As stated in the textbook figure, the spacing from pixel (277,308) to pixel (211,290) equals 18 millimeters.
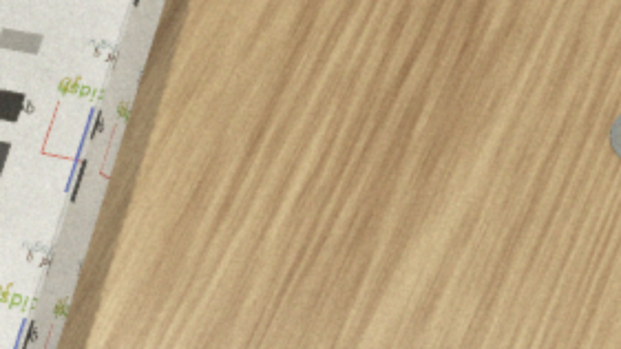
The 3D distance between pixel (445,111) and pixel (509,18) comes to 32 millimeters.
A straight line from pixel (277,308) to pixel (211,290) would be 18 millimeters long.
